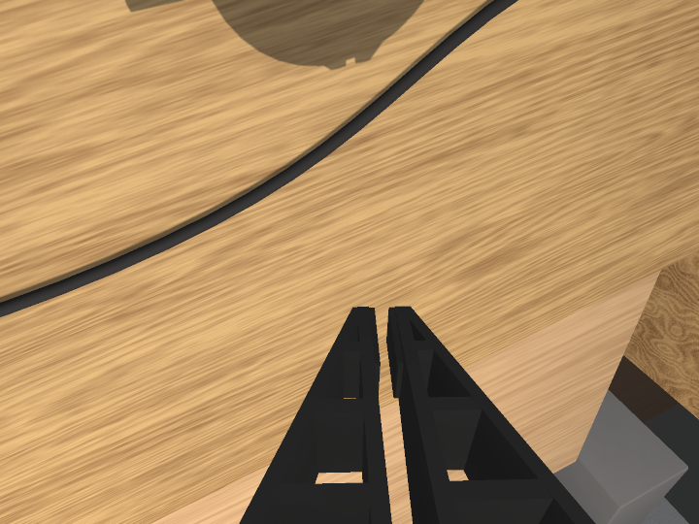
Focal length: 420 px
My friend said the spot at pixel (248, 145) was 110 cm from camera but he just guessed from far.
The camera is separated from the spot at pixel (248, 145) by 18.2 cm.
